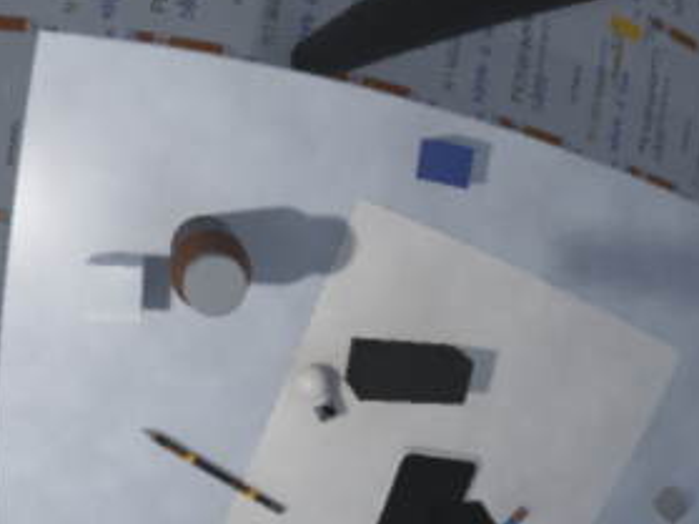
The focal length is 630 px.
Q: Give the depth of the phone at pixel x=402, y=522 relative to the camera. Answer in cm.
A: About 46.9 centimeters from the camera.
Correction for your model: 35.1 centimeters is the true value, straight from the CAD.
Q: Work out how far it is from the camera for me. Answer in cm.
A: It's 35.1 centimeters away.
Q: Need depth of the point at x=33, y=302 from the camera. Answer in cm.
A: Depth: 27.8 centimeters.
